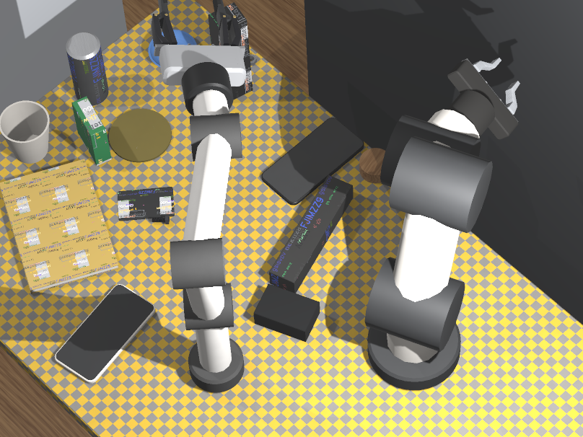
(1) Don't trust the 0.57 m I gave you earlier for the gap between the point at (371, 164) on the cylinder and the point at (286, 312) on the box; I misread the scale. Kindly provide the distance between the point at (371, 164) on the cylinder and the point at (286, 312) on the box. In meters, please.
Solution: About 0.29 m.
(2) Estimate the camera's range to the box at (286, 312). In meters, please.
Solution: About 3.28 m.
